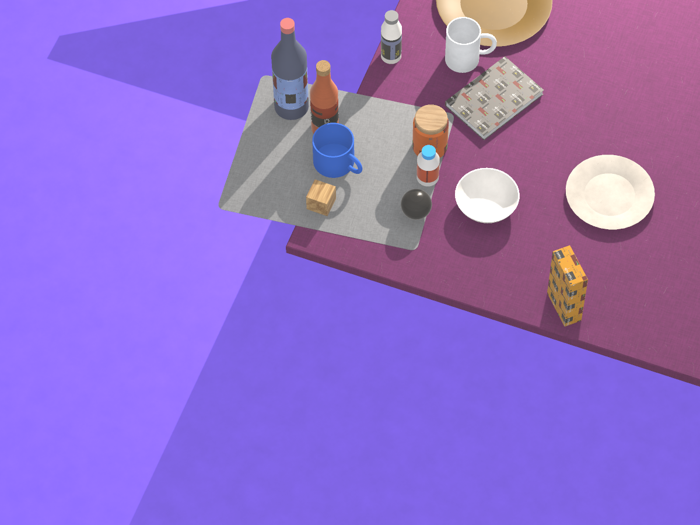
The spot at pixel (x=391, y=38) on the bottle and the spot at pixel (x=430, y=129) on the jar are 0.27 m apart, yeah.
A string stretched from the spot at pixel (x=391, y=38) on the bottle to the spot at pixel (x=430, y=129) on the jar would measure 0.27 m.
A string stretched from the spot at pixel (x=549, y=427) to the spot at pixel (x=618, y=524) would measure 0.3 m.
